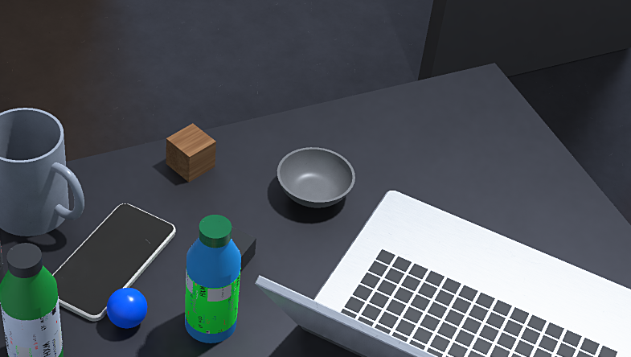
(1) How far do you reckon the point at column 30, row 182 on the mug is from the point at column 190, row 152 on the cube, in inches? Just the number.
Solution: 7
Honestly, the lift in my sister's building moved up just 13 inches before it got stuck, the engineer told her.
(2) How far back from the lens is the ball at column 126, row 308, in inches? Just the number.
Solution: 46
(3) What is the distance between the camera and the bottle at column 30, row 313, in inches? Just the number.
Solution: 42
